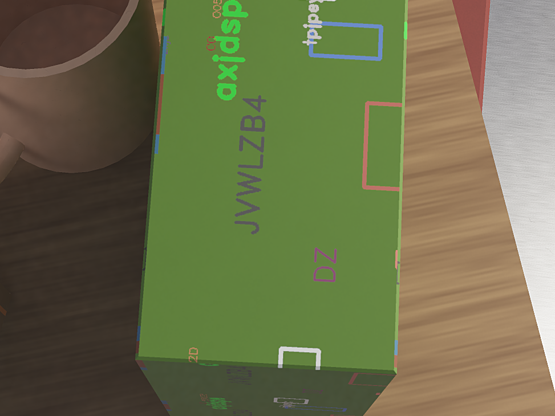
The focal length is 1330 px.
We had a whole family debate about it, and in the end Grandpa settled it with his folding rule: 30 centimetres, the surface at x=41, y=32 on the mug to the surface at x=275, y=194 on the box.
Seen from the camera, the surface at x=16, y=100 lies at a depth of 54 centimetres.
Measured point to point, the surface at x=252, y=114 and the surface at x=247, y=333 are 7 centimetres apart.
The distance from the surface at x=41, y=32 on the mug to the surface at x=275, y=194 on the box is 30 centimetres.
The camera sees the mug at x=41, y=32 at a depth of 66 centimetres.
